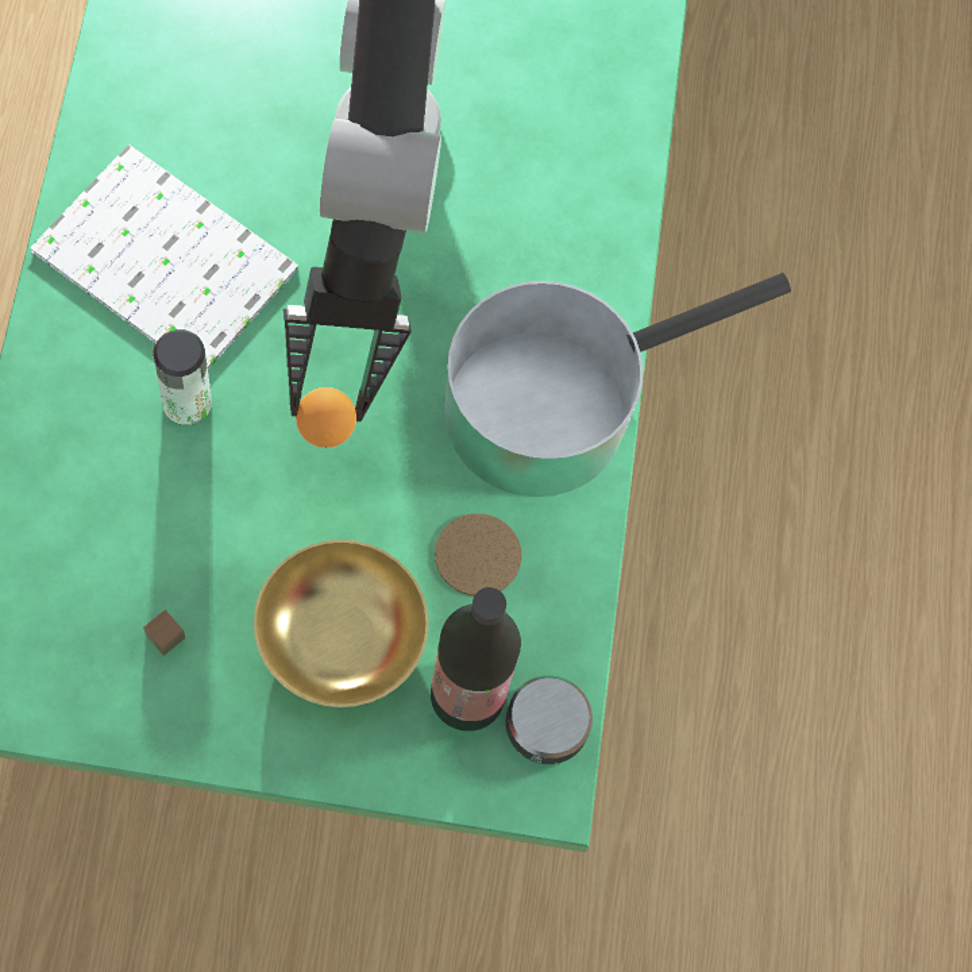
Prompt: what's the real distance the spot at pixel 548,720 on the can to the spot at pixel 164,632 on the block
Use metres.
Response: 0.4

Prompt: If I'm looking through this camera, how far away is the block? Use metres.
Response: 2.04

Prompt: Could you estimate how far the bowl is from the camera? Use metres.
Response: 2.07

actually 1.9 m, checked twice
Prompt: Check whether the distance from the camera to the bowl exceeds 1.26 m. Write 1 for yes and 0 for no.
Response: 1

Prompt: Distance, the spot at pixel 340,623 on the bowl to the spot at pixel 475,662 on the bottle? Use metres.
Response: 0.24

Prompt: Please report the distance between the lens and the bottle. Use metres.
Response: 1.69

